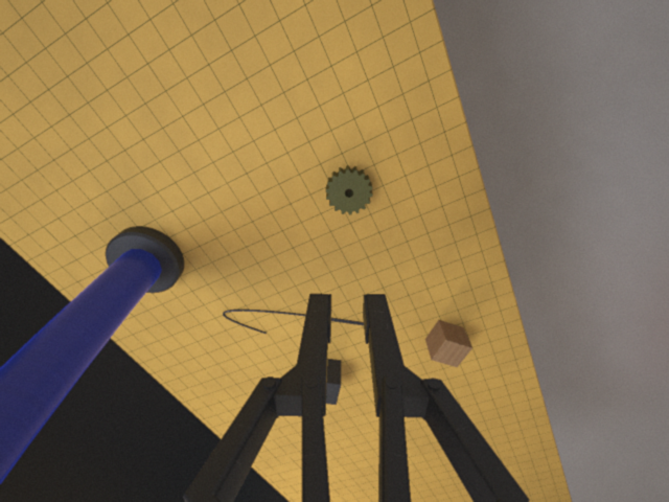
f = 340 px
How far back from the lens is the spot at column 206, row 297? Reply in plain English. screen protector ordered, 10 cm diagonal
About 46.6 cm.

